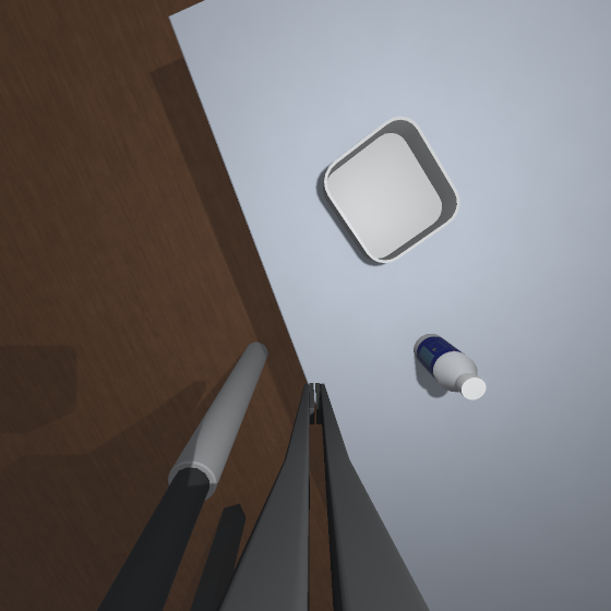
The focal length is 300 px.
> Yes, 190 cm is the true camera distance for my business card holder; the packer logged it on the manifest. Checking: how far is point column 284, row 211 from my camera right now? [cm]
46.4 cm
